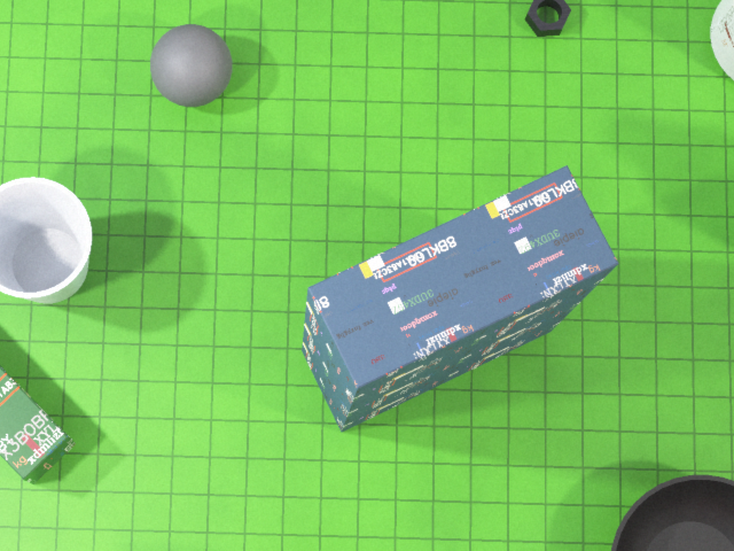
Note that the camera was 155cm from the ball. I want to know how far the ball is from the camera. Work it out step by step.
Distance from the camera = 155.0 cm, as given
No estimate is needed, so the answer is 155.0 cm.
